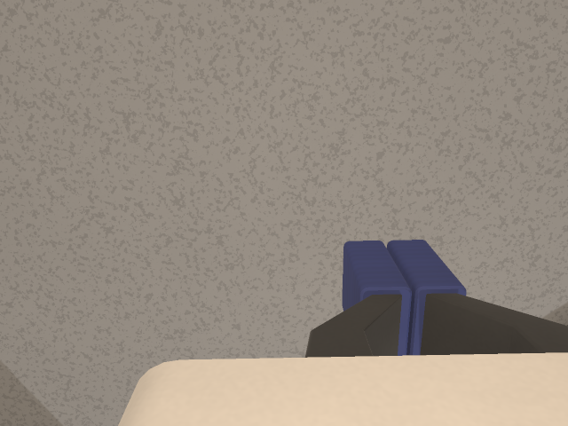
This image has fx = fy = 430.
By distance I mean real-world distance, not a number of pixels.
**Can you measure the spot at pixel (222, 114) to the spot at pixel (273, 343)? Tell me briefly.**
Just about 5.3 in.

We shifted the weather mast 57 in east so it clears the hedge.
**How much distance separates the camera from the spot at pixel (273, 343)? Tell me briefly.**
About 10.1 in.

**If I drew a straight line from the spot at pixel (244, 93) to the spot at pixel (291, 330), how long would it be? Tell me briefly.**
I'd say 5.3 in.

